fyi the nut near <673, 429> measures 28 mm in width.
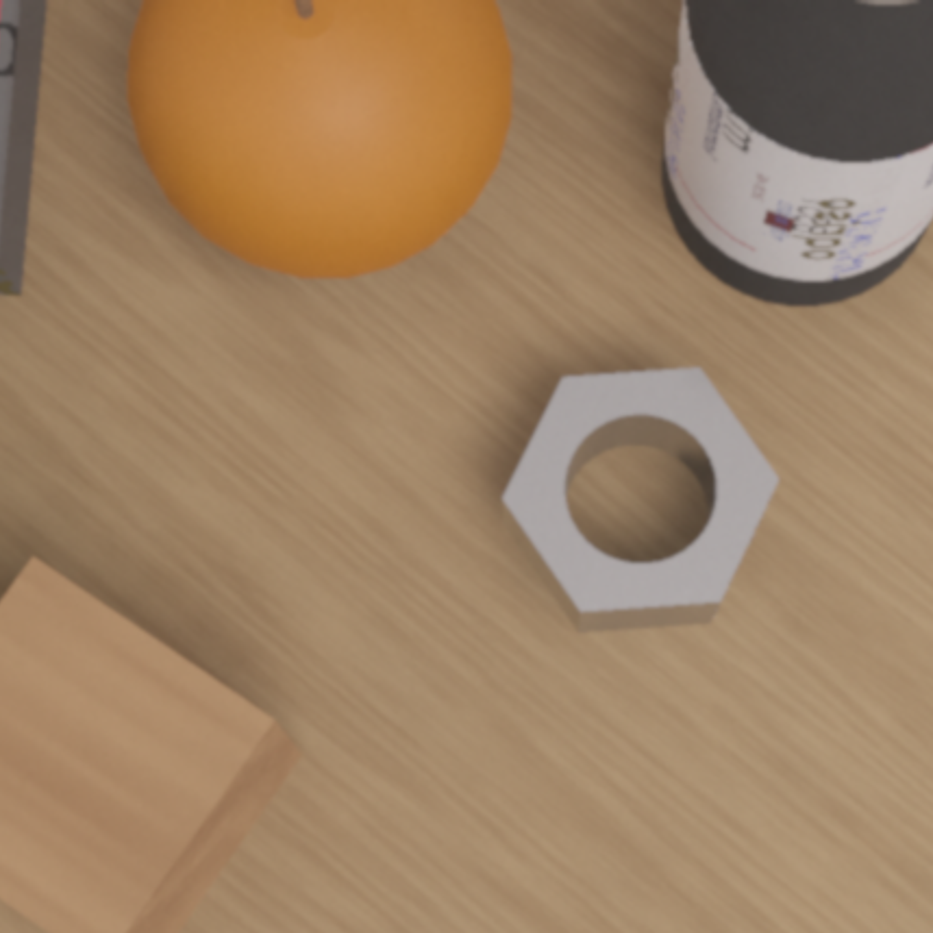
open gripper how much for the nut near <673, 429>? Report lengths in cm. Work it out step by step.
Real size: about 2.8 cm (as stated)
There's nothing to calculate: the width is 2.8 cm.
